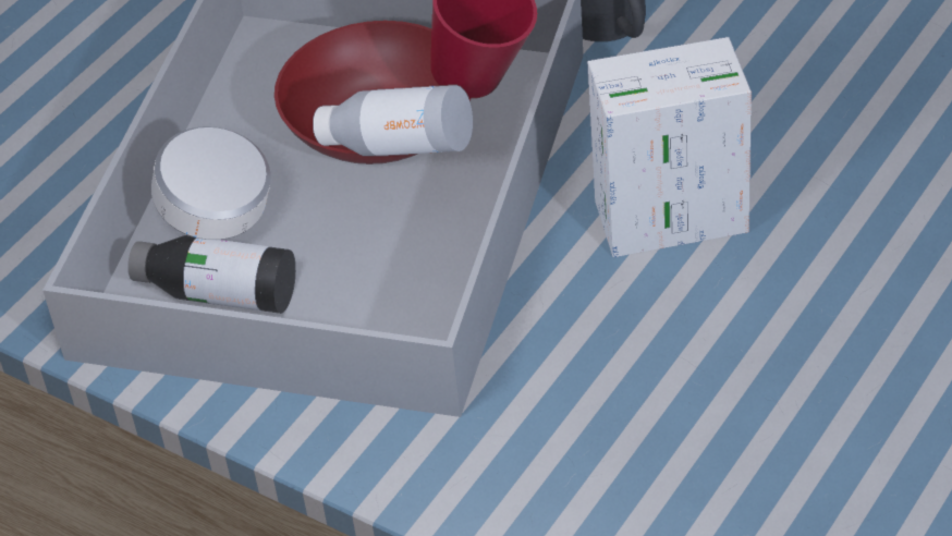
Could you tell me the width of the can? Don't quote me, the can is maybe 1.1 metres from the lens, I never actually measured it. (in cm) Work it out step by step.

Depth ≈ 166.6 cm
Edges: (154, 173), (268, 192)
Span in pixels = √((268 − 154)² + (192 − 173)²) = 116 px
Focal length ≈ 2260 px
True span = depth × span in pixels / focal length = 166.6 × 116 / 2260 = 8.6 cm
